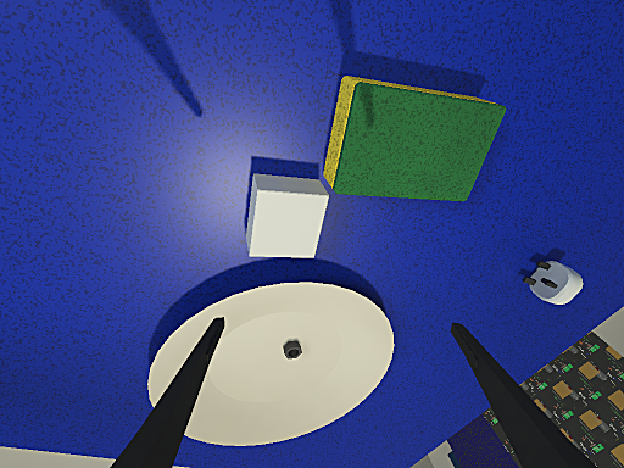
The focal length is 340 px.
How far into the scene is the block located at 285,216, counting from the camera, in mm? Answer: 234 mm
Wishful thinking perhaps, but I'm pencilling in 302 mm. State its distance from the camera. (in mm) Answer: 234 mm
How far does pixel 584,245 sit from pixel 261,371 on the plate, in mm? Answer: 377 mm
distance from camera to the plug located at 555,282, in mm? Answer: 358 mm
